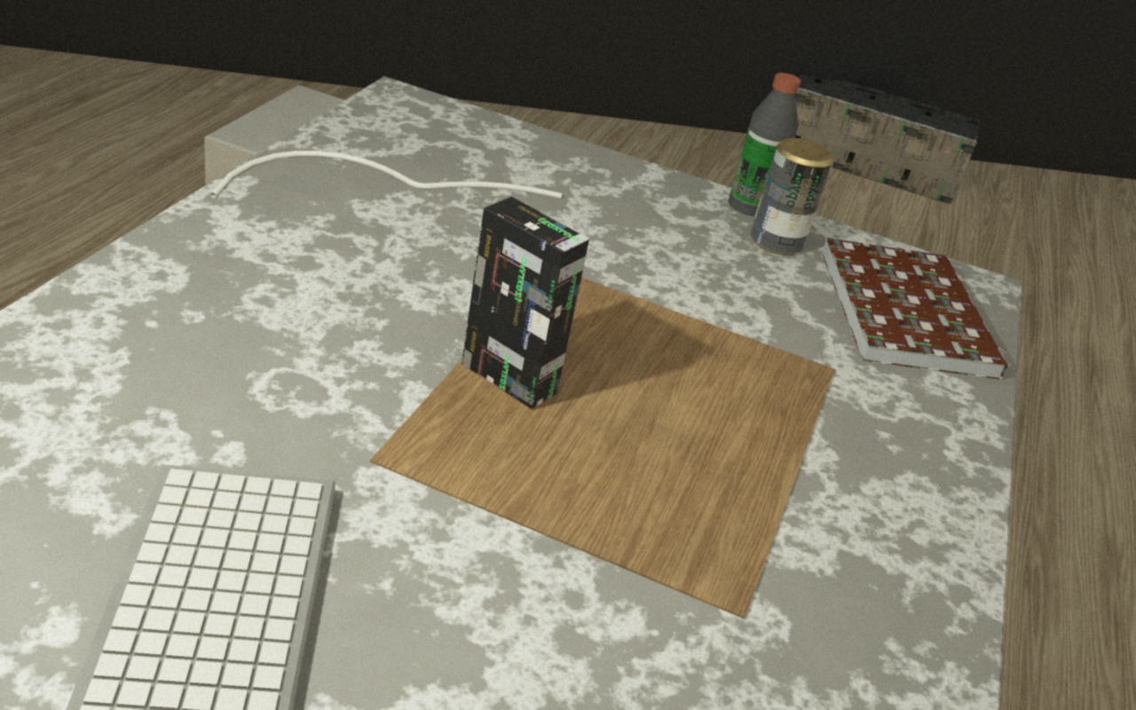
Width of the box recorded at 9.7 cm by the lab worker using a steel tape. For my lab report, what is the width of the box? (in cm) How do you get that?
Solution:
Real span = 9.7 cm, as given
So the width is 9.7 cm.
